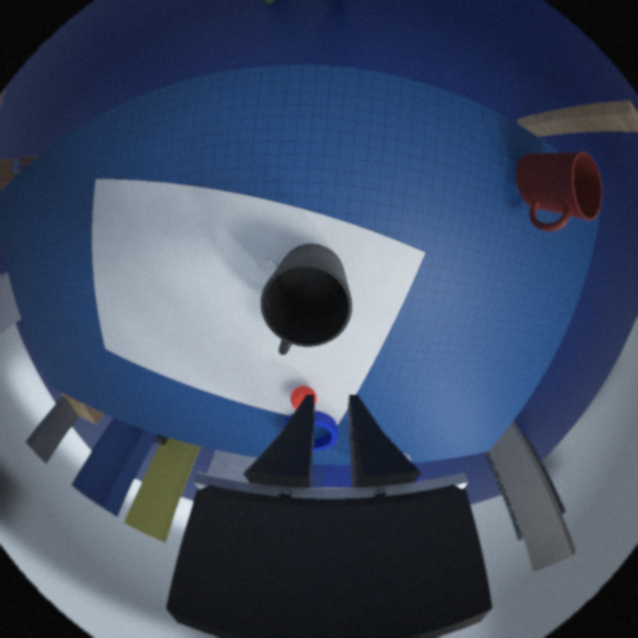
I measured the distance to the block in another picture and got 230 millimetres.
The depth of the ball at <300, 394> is 324 millimetres.
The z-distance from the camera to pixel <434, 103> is 173 millimetres.
